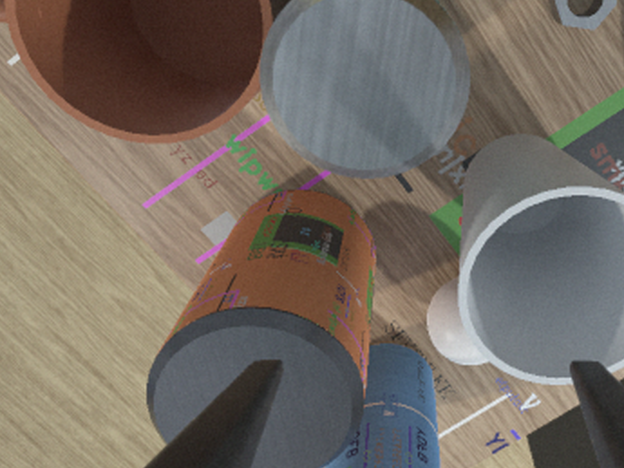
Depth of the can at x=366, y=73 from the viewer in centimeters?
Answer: ~14.3 centimeters
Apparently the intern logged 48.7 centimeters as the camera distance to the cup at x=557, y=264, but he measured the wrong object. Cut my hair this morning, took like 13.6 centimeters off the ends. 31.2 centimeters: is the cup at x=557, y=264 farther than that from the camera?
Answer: No
